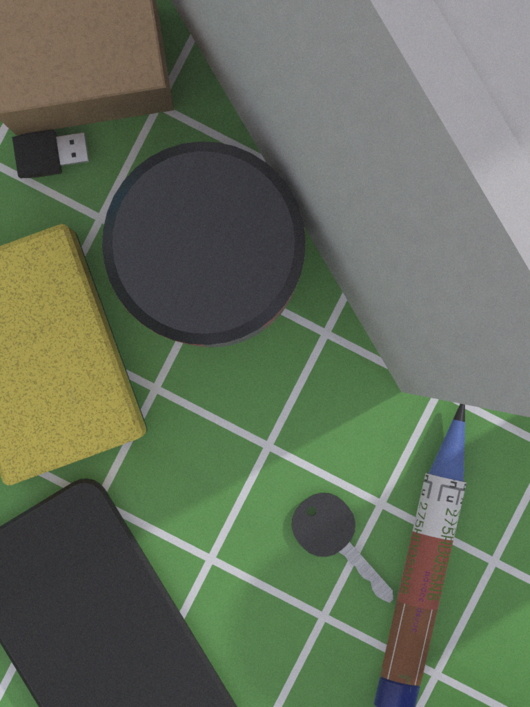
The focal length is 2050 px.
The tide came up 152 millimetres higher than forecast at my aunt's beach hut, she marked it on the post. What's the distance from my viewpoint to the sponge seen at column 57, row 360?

810 millimetres

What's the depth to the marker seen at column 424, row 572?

832 millimetres

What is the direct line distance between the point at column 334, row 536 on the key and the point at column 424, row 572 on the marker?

41 millimetres

